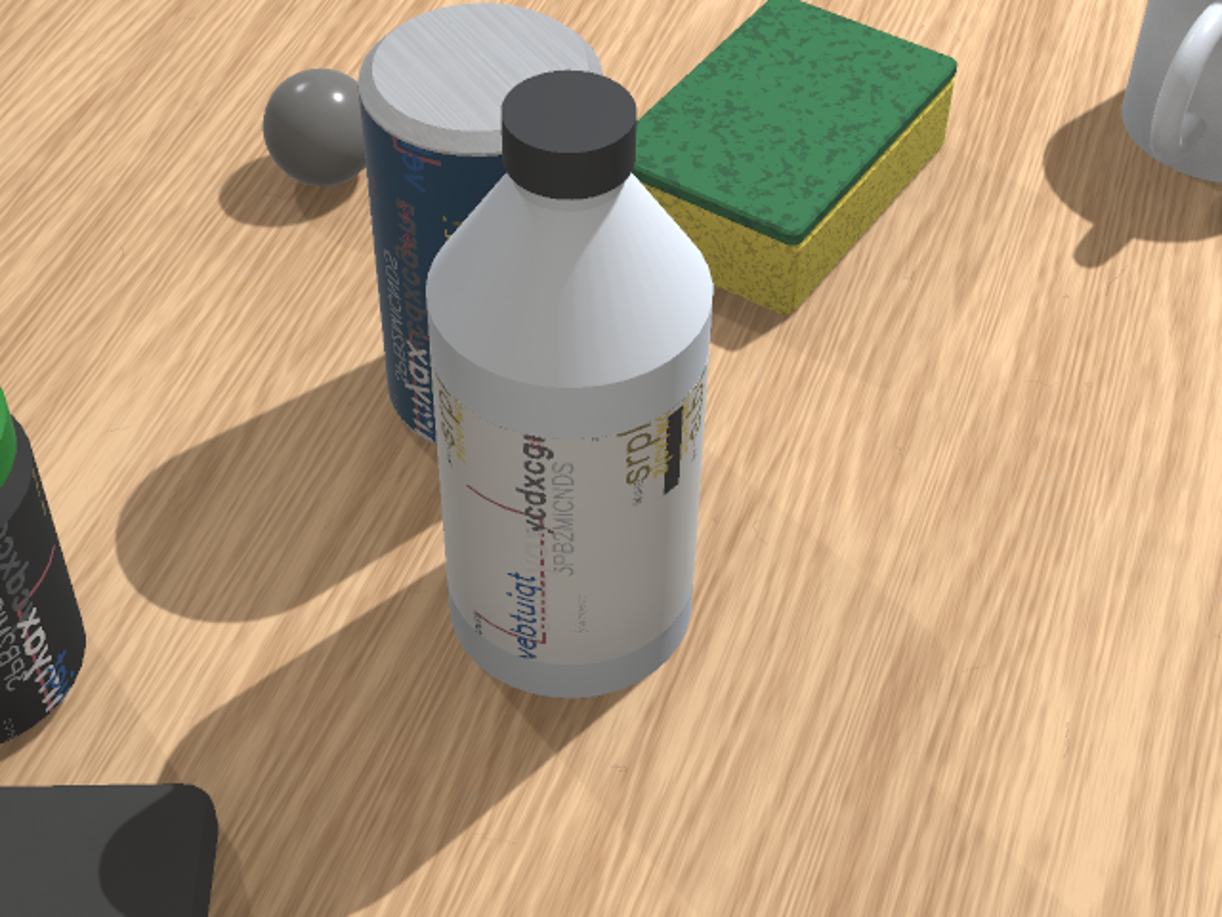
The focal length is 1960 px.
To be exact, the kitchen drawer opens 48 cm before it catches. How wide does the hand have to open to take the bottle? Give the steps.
Distance ≈ 47.4 cm
Edge pixels: (432, 383), (705, 383)
Span in the image = 705 − 432 = 273 px
Real span = distance × span in the image ÷ focal length = 47.4 × 273 ÷ 1960 = 6.6 cm
